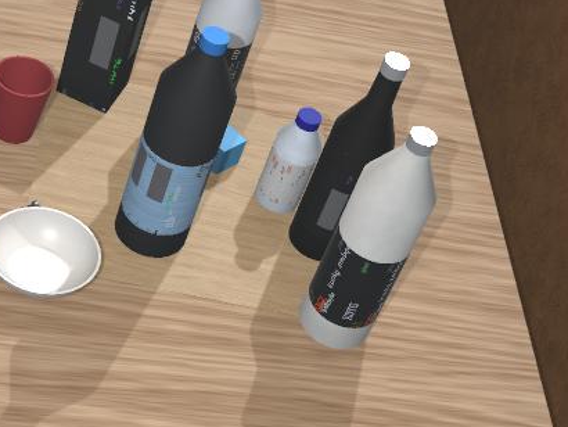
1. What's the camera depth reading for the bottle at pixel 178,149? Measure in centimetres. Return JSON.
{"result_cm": 161}
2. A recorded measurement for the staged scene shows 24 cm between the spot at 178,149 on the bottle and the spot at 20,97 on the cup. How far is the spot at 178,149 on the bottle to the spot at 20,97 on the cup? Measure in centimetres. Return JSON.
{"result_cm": 24}
